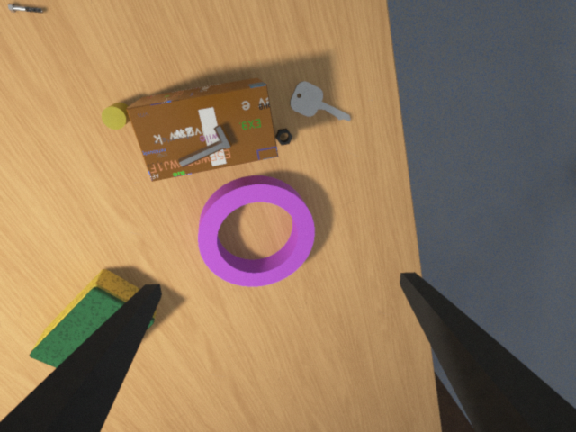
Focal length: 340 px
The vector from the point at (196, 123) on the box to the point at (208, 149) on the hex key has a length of 1.9 cm.
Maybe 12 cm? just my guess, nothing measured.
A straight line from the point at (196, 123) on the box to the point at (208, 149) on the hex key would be 1.9 cm long.
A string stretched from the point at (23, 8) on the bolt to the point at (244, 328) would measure 34.1 cm.
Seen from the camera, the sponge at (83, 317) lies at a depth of 30.4 cm.
